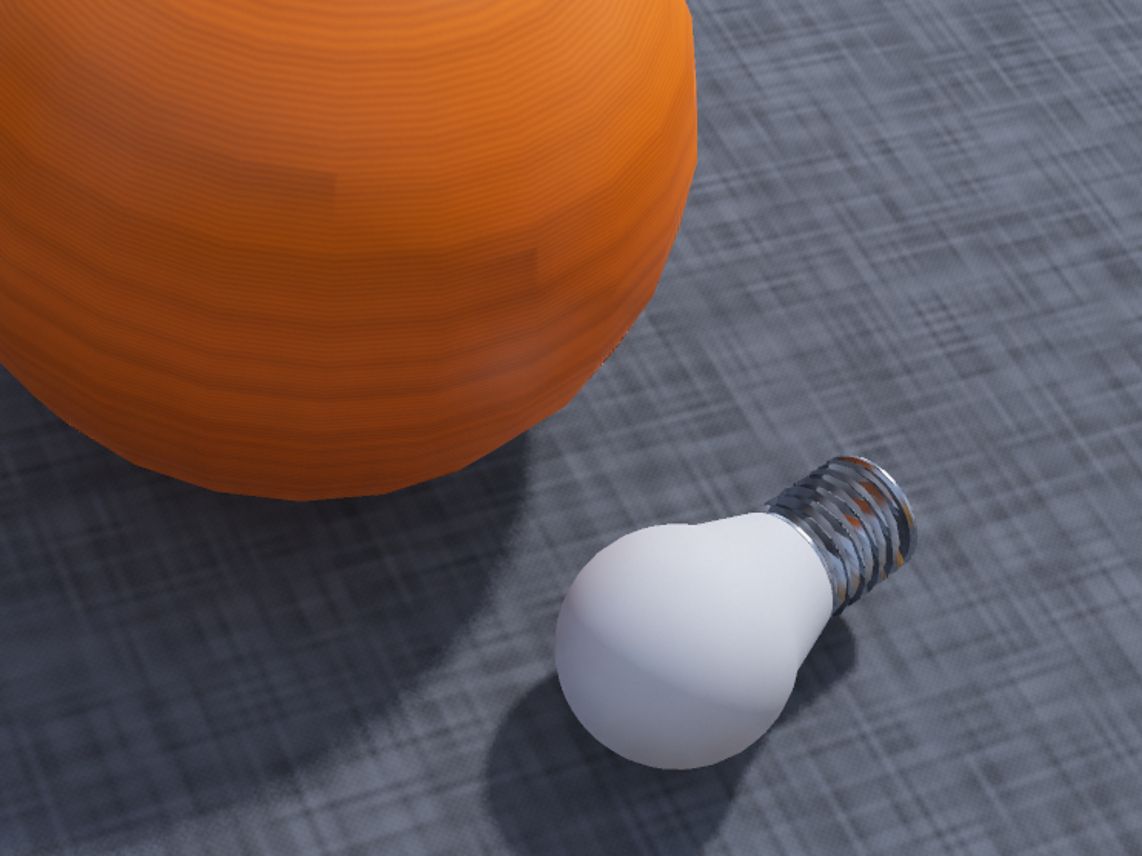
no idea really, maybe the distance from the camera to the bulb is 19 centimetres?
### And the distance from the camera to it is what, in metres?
That's 0.234 meters.

